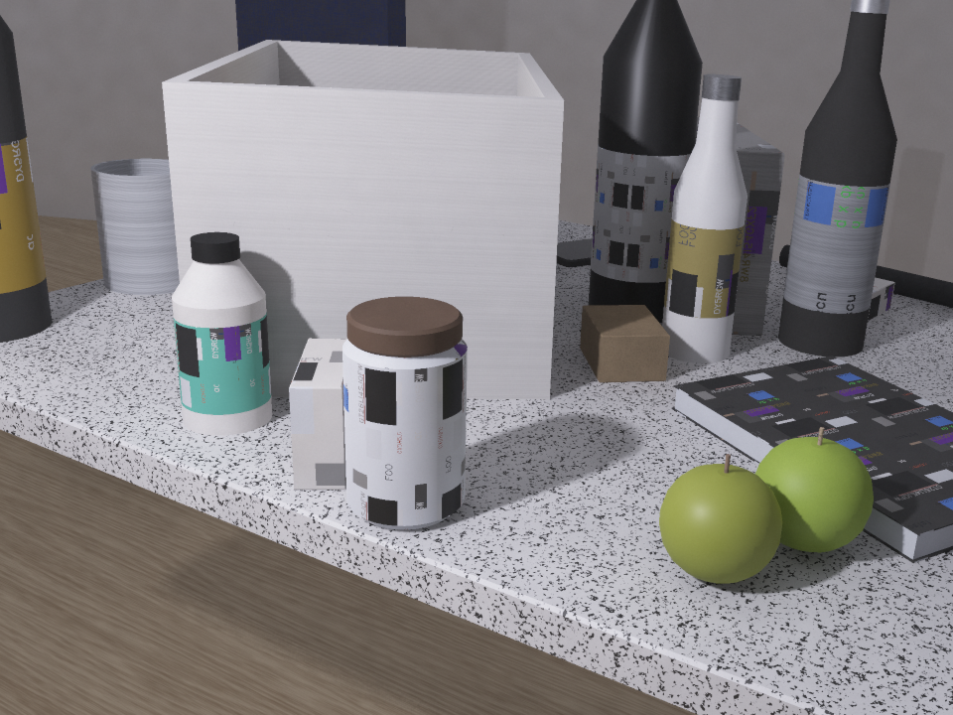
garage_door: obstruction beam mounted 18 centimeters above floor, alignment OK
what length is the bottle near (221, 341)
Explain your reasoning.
Depth ~ 66.6 cm
Opposite edges: (214, 233), (227, 434)
Size in the image = sqrt((227 - 214)**2 + (434 - 233)**2) = 201 px
Focal length ~ 1020 px
Actual size = depth * size in the image / focal length = 66.6 * 201 / 1020 = 13.1 cm
